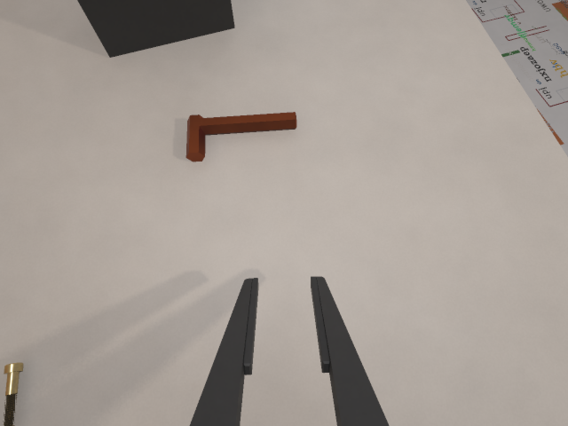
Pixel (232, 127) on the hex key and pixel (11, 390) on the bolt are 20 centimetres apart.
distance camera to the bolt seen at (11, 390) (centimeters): 18.7
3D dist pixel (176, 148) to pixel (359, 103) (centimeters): 14.3
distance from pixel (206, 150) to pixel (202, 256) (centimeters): 7.9
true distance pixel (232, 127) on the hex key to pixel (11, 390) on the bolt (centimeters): 20
